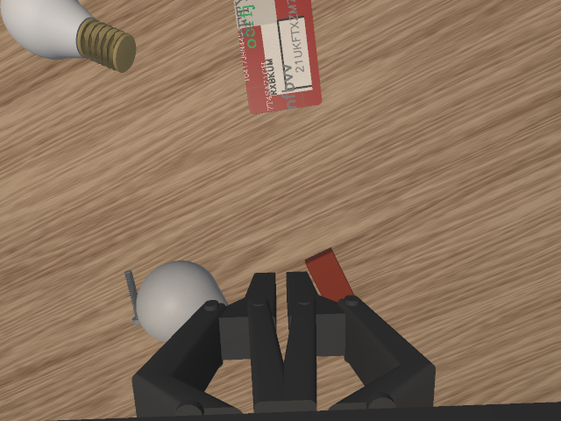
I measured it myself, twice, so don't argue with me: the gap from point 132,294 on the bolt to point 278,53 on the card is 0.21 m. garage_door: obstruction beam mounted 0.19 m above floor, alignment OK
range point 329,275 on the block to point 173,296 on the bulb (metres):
0.11
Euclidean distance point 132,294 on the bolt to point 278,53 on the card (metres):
0.21
